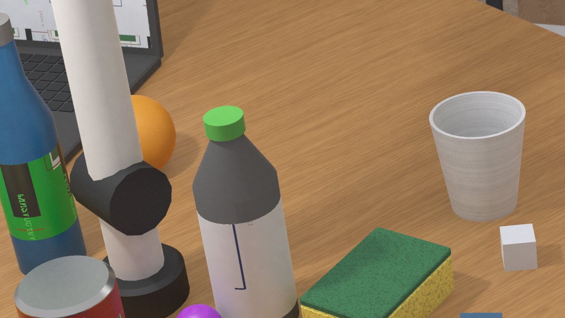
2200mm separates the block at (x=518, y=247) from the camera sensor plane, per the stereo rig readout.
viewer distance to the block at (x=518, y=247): 2200mm
